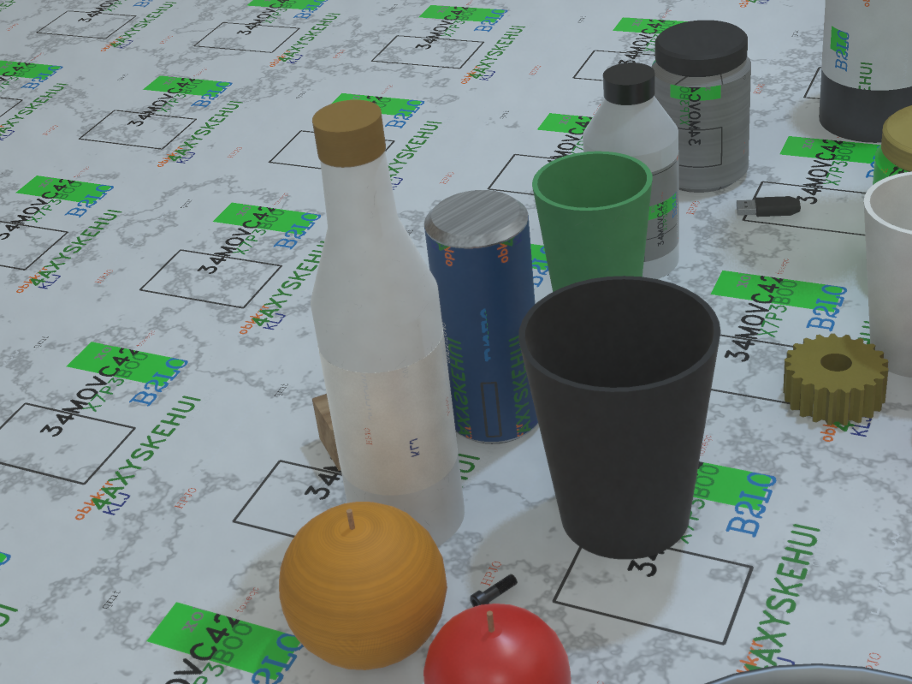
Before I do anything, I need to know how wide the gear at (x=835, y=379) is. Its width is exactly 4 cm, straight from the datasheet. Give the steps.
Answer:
Real span ~ 4.0 cm (from the question)
Answer: 4.0 cm
